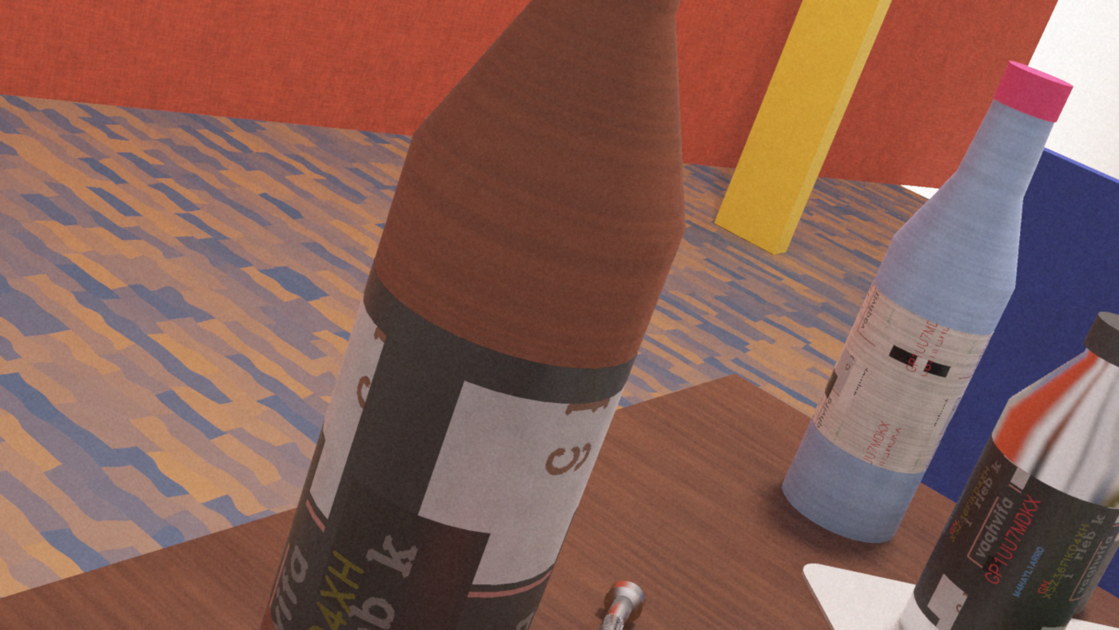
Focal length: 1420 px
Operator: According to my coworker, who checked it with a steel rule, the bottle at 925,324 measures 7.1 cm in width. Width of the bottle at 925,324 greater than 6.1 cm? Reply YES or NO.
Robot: YES
